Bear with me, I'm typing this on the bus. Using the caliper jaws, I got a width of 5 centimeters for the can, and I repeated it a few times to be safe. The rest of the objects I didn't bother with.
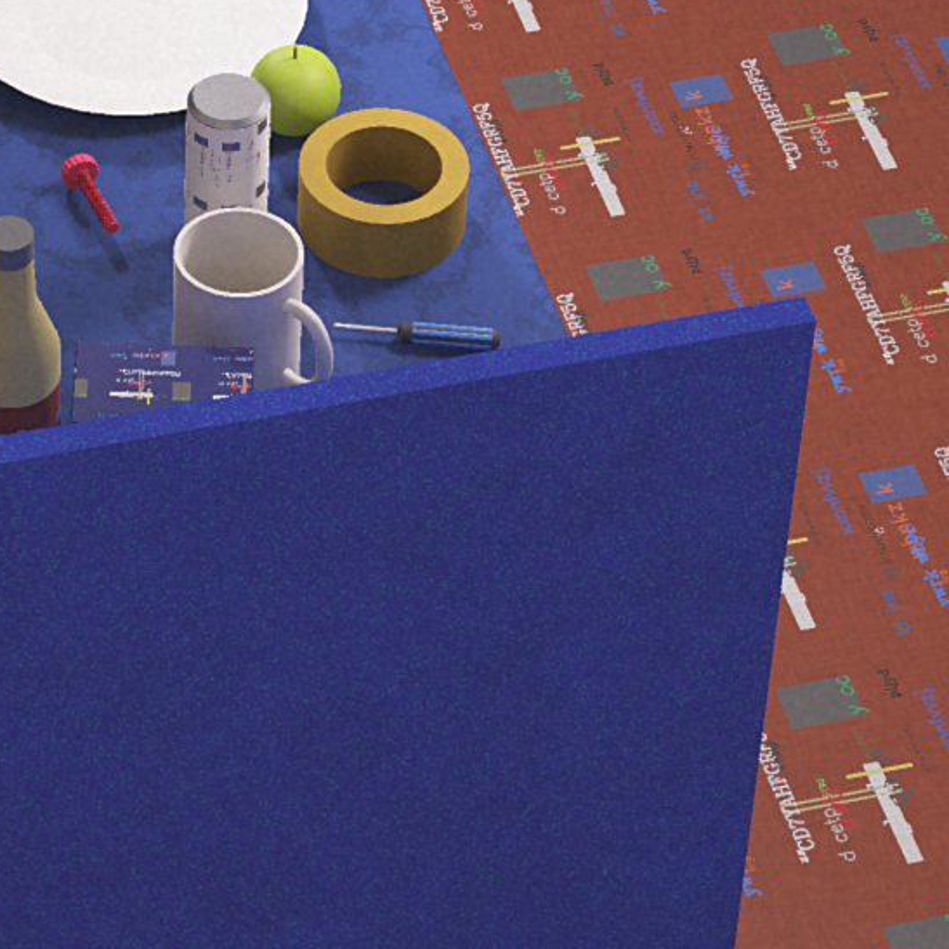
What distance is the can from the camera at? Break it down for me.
Actual size ≈ 5.0 cm (from the question)
Edge pixels: (185, 149), (267, 150)
Size in the image = sqrt((267 - 185)^2 + (150 - 149)^2) = 82 px
Focal length ≈ 5340 px
Distance = focal length * actual size / size in the image = 5340 * 5.0 / 82 = 325.6 cm
